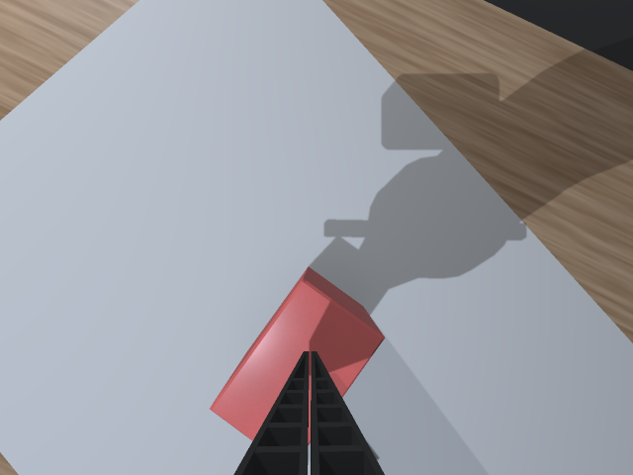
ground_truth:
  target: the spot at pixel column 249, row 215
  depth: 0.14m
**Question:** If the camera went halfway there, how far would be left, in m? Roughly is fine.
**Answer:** 0.07m

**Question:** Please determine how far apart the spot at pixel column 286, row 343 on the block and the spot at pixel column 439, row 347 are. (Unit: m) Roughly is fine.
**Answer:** roughly 0.1m

